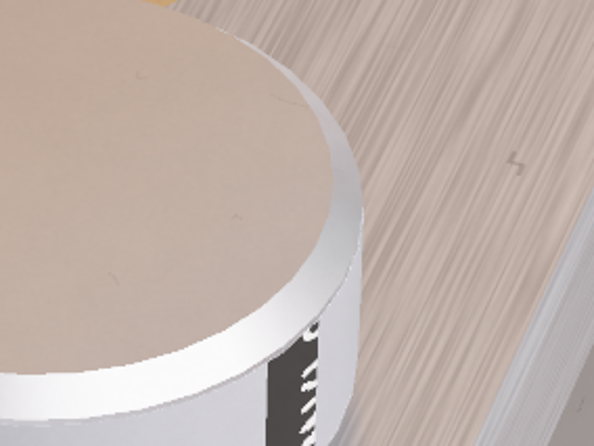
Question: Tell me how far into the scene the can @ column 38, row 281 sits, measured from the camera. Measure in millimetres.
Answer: 744

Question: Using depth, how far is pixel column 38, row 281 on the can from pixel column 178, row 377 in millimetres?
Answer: 24

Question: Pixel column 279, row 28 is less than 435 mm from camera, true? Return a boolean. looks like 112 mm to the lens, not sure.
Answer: False

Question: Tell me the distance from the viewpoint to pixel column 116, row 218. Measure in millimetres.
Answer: 753

